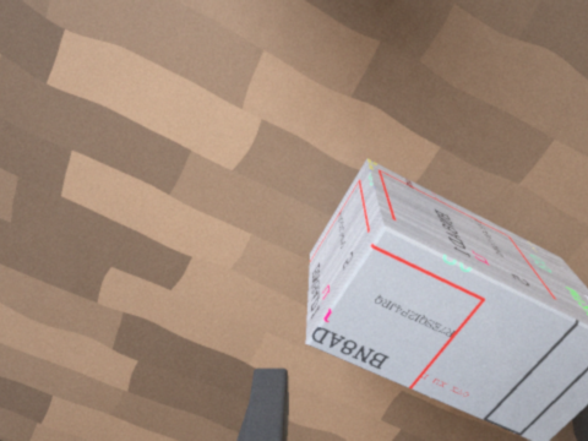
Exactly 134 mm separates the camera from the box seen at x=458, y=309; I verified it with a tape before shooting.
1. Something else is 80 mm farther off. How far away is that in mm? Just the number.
214
